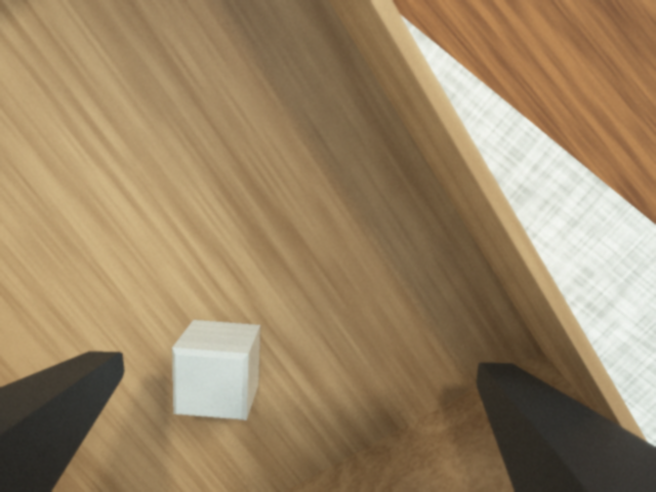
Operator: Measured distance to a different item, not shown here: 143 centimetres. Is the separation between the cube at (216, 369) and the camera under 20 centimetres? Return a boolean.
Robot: true
